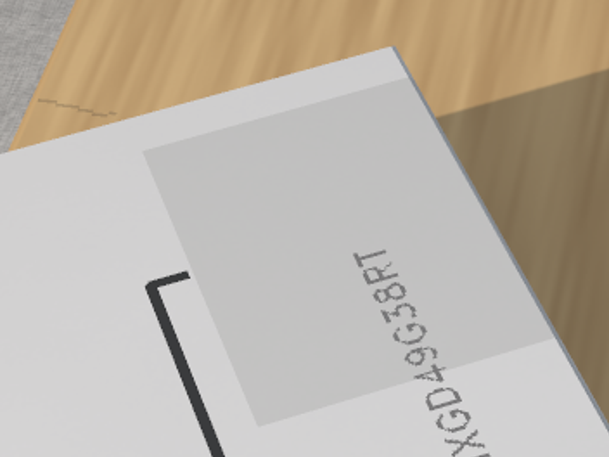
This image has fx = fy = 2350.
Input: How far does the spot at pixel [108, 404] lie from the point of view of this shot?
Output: 27.2cm
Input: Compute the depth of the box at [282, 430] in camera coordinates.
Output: 26.7cm
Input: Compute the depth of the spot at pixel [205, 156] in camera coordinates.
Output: 30cm
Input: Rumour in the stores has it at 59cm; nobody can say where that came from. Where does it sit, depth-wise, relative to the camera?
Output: 30cm
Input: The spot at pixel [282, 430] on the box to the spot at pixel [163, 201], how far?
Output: 4.1cm
